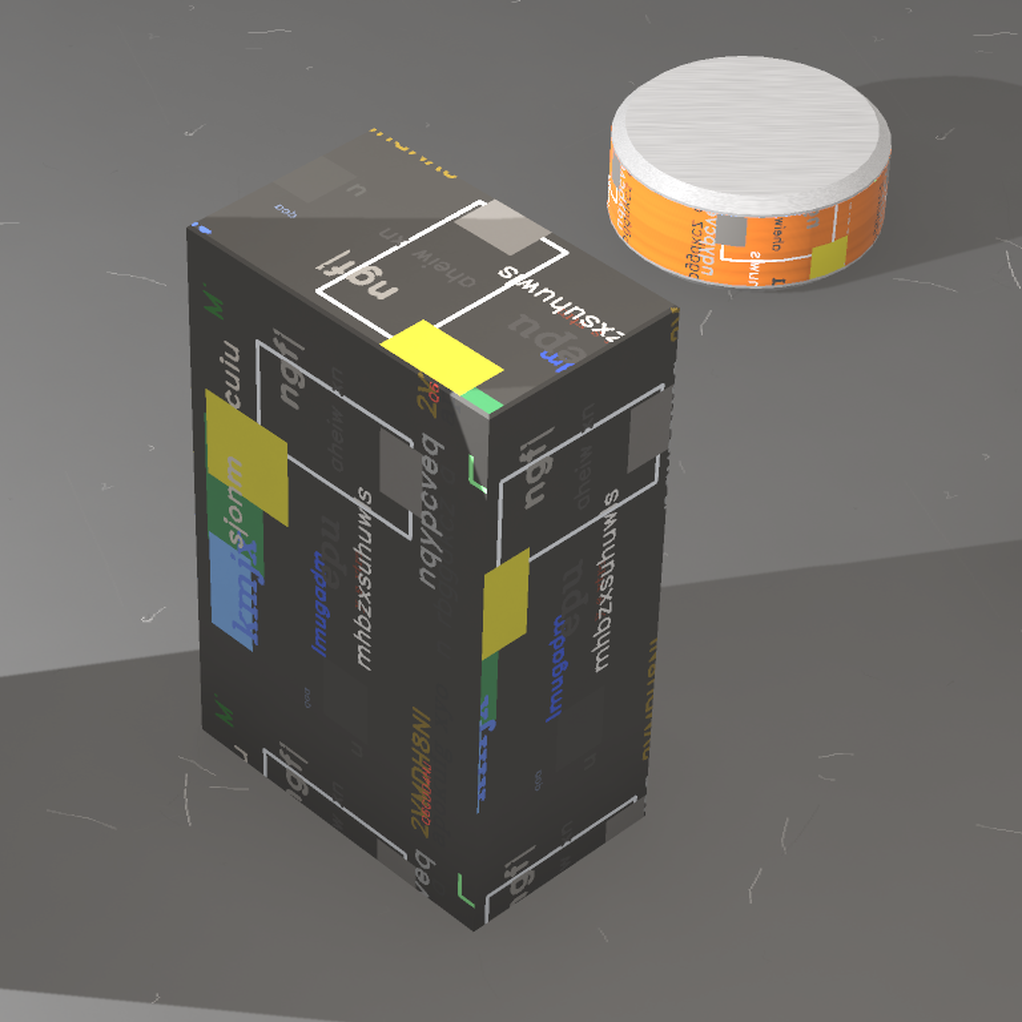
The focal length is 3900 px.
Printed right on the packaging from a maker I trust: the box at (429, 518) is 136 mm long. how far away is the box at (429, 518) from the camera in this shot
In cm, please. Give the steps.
True span ≈ 13.6 cm (from the question)
Endpoints: (392, 870), (440, 166)
Apparent span = √((440 − 392)² + (870 − 166)²) = 706 px
Depth = focal length × true span ÷ apparent span = 3900 × 13.6 ÷ 706 = 75.1 cm
